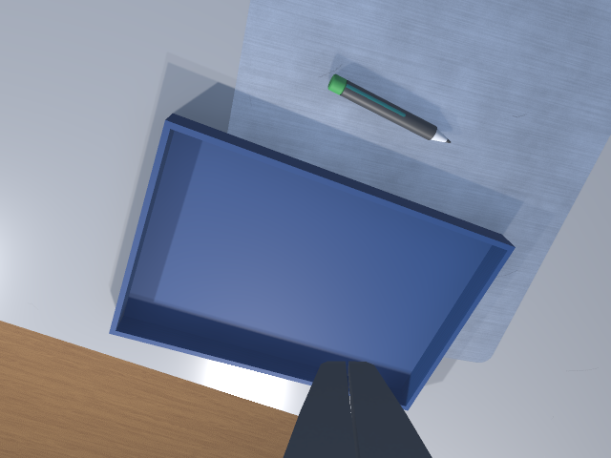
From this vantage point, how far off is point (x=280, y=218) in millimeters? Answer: 383 millimeters
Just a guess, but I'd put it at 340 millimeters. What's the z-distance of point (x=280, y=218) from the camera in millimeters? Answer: 383 millimeters
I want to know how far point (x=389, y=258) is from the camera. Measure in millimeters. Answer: 406 millimeters
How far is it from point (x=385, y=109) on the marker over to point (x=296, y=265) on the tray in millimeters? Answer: 157 millimeters
